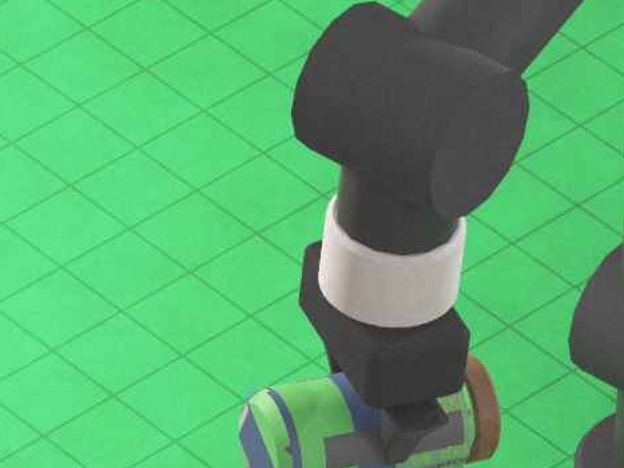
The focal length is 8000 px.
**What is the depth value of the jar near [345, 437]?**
4.21 m

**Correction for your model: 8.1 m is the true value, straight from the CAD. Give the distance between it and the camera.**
8.1 m

